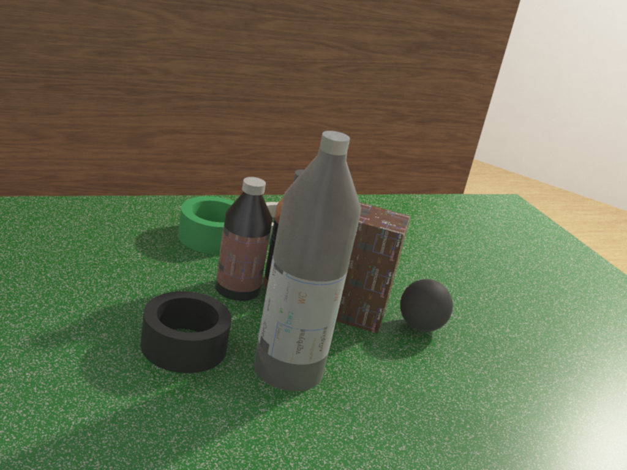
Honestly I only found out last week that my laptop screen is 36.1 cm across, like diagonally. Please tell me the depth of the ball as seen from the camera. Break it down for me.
Real size ≈ 7.2 cm
Edges: (400, 305), (452, 305)
Size in the image = 452 - 400 = 52 px
Focal length ≈ 760 px
Distance from the camera = focal length * real size / size in the image = 760 * 7.2 / 52 = 105.2 cm
